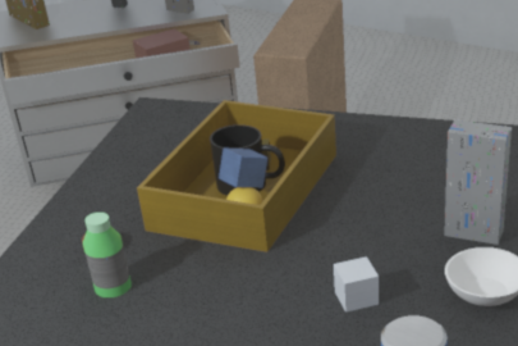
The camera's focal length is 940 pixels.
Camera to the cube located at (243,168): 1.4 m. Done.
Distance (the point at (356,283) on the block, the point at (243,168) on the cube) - 0.3 m.
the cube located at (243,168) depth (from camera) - 1.4 m.
